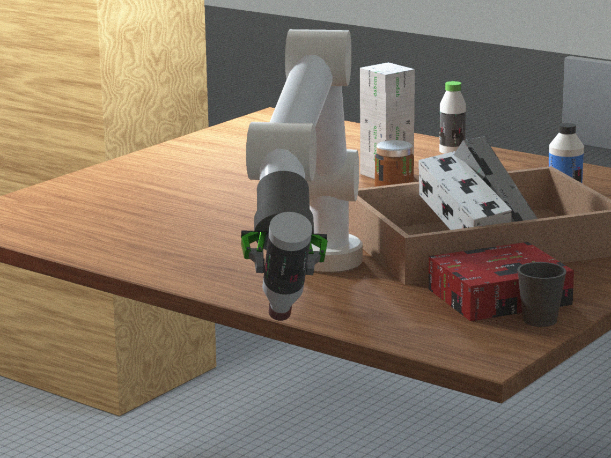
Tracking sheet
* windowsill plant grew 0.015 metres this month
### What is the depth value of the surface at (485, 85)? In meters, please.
It's about 7.04 metres away.

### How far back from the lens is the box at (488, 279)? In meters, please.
Looks like 2.28 metres.

